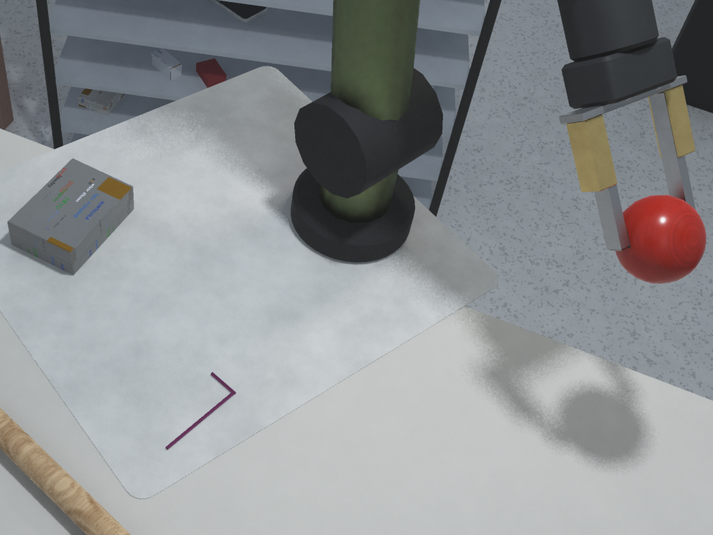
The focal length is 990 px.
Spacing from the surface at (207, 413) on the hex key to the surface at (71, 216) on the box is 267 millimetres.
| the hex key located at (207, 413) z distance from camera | 950 millimetres |
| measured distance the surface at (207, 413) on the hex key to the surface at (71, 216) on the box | 267 millimetres |
